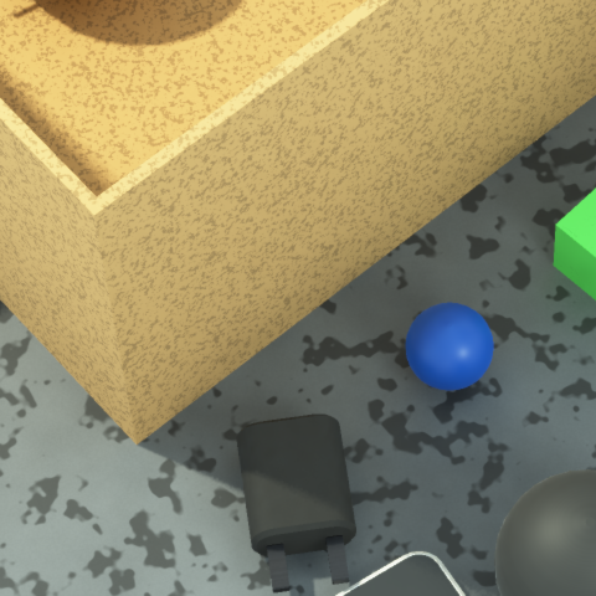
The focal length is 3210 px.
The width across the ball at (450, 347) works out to 32 mm.
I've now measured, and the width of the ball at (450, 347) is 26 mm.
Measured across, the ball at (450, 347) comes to 26 mm.
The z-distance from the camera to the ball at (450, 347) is 968 mm.
